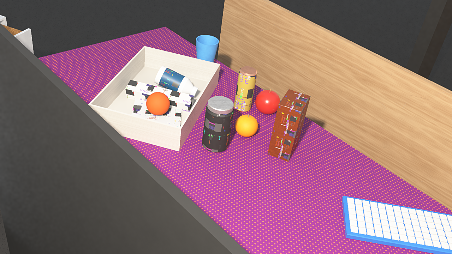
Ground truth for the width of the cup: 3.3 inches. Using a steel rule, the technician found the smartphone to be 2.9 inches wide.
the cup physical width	3.3 inches
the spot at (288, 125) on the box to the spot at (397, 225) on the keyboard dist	17.1 inches
